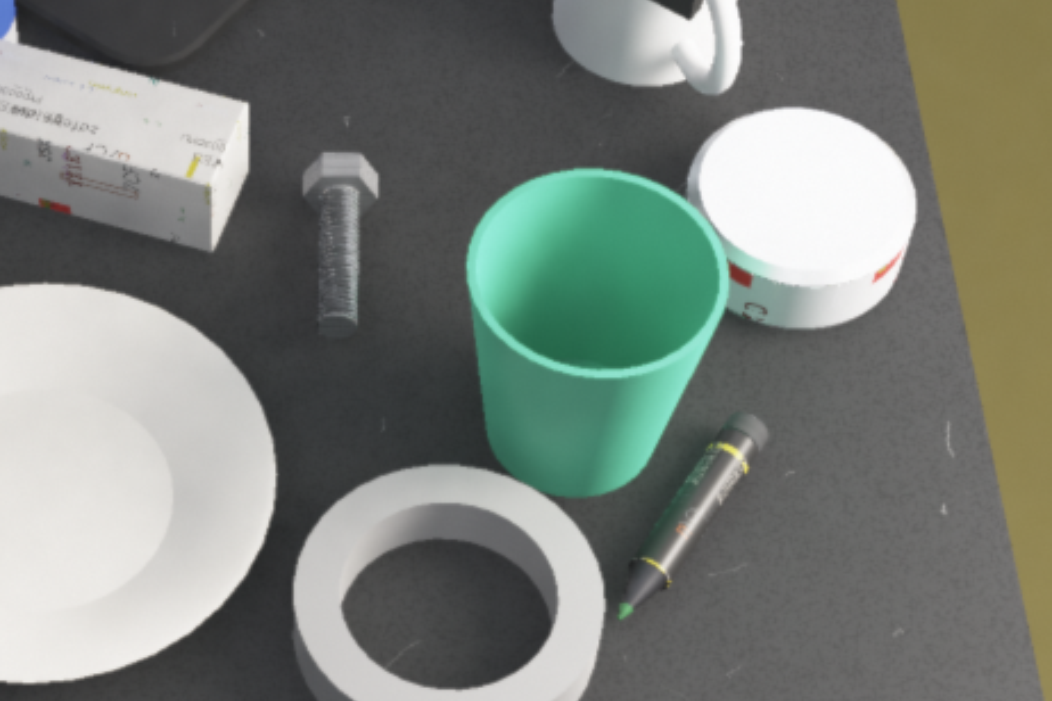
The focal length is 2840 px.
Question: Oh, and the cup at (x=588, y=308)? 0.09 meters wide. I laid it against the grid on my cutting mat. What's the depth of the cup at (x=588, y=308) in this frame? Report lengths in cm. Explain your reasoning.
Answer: Actual size = 9.0 cm (as stated)
Endpoints: (467, 272), (685, 381)
Size in pixels = sqrt((685 - 467)^2 + (381 - 272)^2) = 244 px
Distance from the camera = focal length * actual size / size in pixels = 2840 * 9.0 / 244 = 104.8 cm
